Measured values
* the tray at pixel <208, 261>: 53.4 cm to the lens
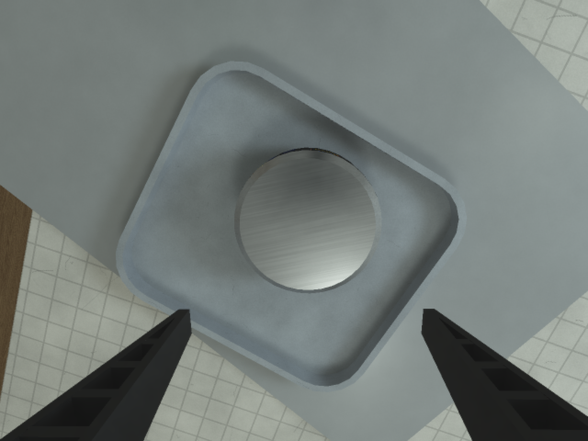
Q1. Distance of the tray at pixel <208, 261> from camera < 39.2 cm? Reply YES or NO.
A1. NO

